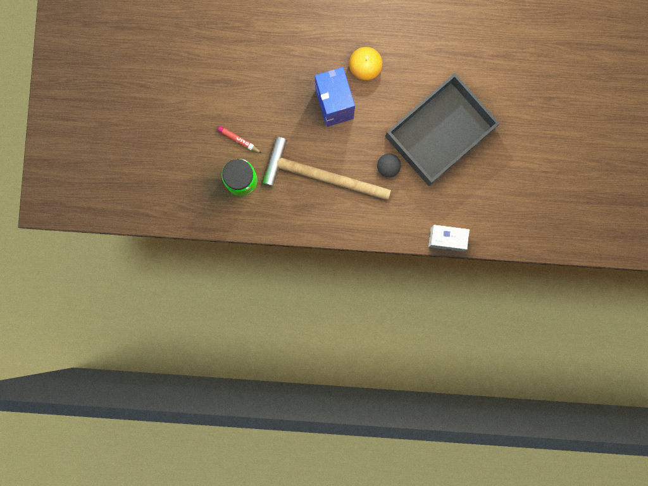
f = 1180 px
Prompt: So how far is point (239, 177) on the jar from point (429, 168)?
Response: Straight-line distance, point (239, 177) on the jar to point (429, 168): 0.44 meters.

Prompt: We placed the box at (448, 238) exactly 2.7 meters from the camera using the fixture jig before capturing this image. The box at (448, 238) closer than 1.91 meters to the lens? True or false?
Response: false

